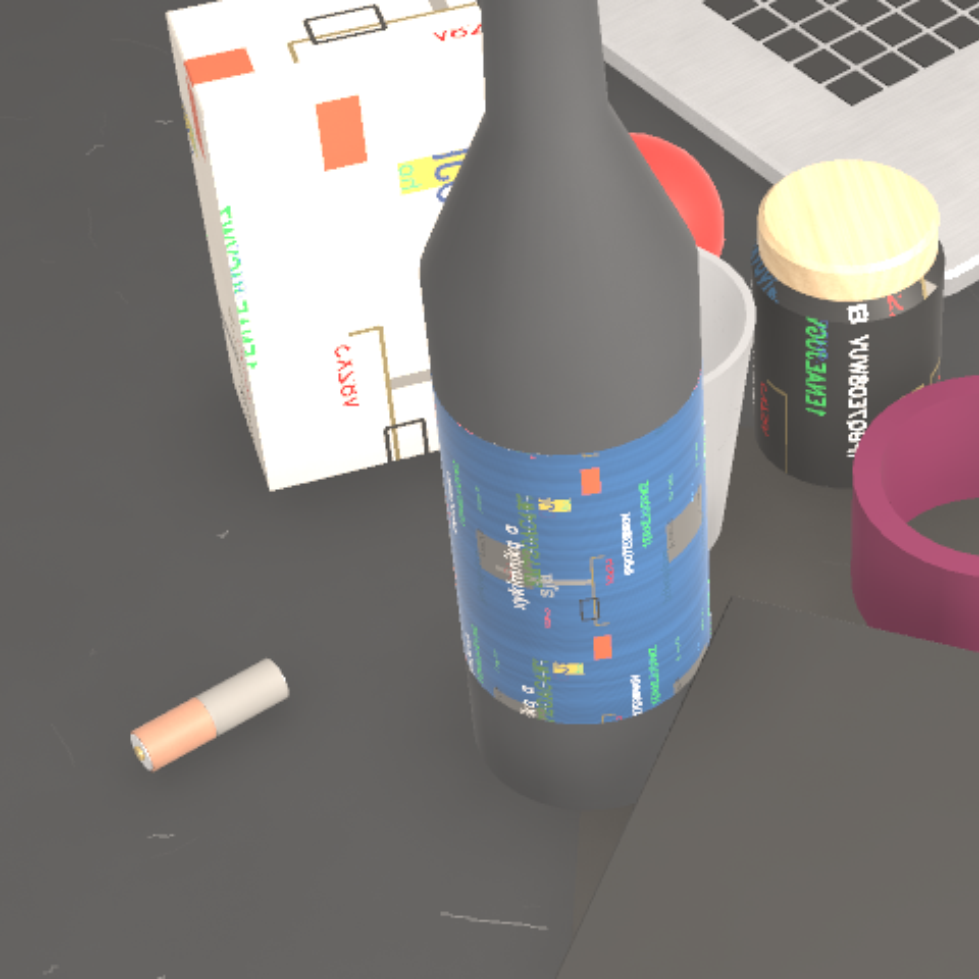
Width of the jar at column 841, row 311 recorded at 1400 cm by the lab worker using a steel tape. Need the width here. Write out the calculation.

1400 cm can't be right, so I'll go by the picture.
Distance ≈ 94.3 cm
Edges: (755, 324), (941, 324)
Size in the image = 941 - 755 = 186 px
Focal length ≈ 2880 px
Real size = distance * size in the image / focal length = 94.3 * 186 / 2880 = 6.1 cm
